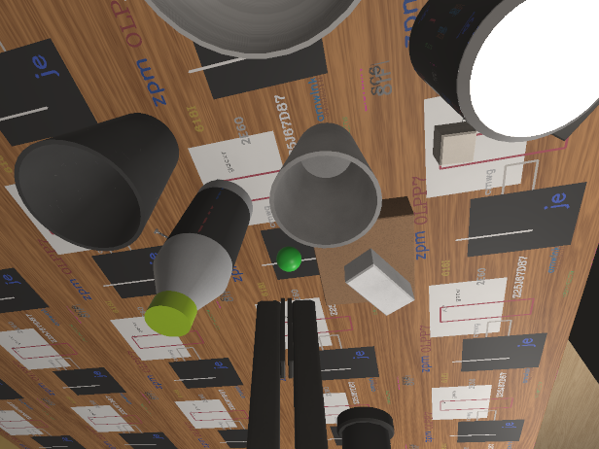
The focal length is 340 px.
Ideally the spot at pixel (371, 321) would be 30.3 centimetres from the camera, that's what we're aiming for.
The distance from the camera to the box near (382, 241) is 30.9 centimetres.
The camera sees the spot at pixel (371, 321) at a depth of 41.8 centimetres.
